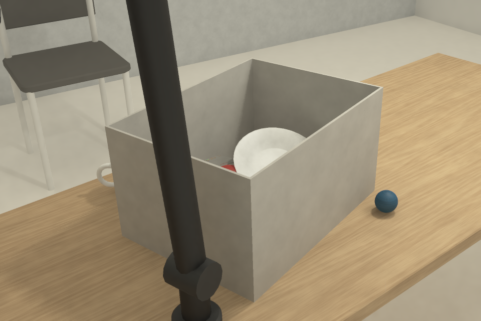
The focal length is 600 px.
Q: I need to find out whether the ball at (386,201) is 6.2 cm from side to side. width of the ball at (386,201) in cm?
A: Approx. 4.1 cm
